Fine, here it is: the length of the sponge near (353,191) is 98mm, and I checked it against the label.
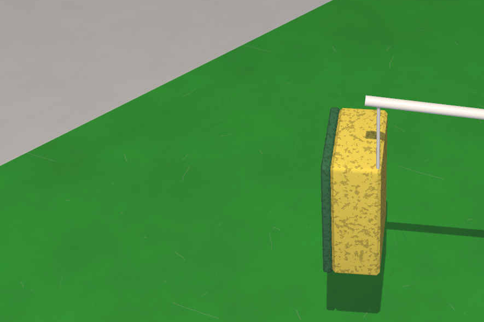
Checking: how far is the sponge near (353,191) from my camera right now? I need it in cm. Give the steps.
Actual size ≈ 9.8 cm (from the question)
Edges: (352, 273), (354, 109)
Apparent size = √((354 - 352)² + (273 - 109)²) = 164 px
Focal length ≈ 1360 px
Depth = focal length · actual size / apparent size = 1360 · 9.8 / 164 = 81.3 cm
